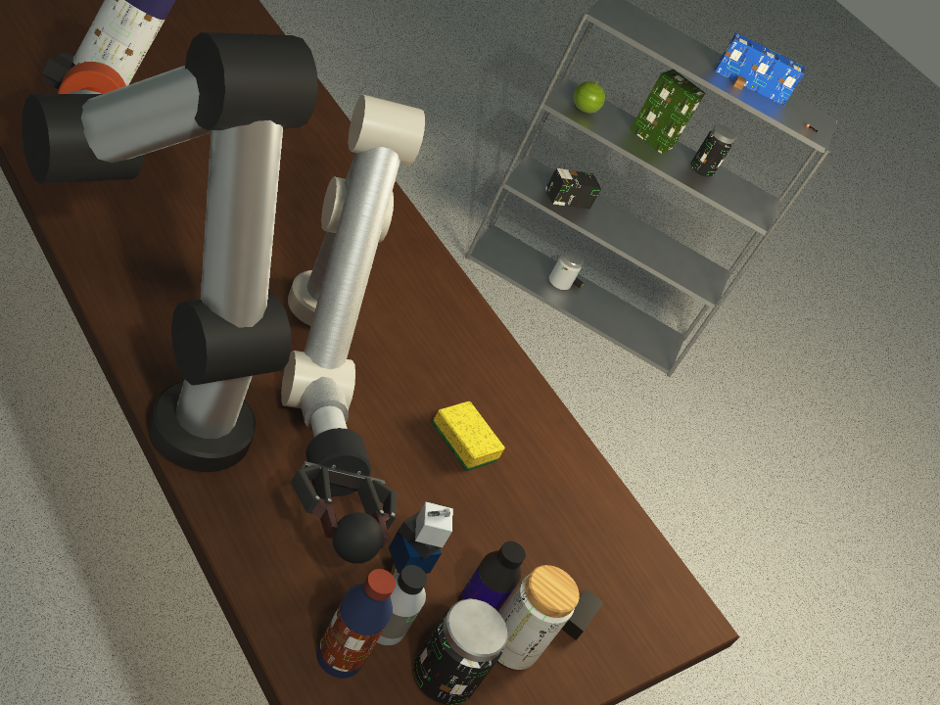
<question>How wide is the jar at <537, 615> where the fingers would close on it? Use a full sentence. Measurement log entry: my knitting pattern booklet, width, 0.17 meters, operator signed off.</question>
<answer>The jar at <537, 615> has a width of 0.06 meters.</answer>
